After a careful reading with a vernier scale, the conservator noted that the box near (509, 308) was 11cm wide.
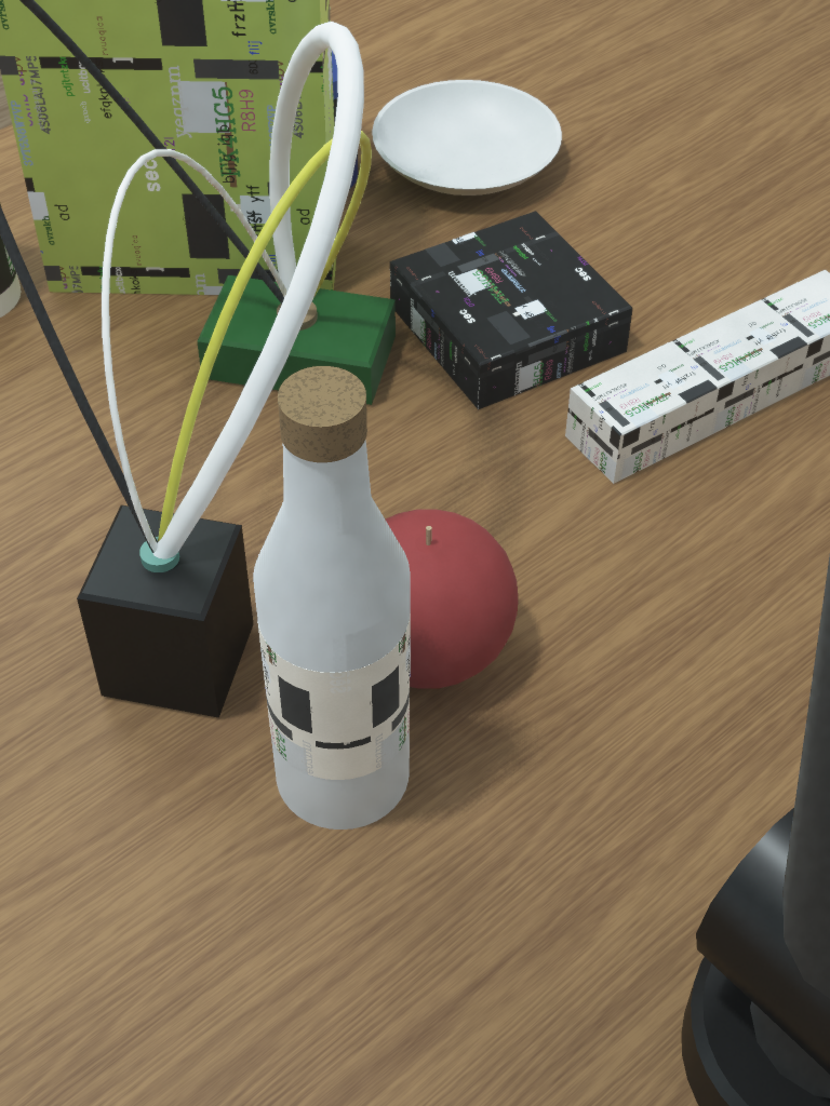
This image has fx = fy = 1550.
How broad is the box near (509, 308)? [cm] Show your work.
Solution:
True size = 11.0 cm (given)
No estimate is needed, so the answer is 11.0 cm.
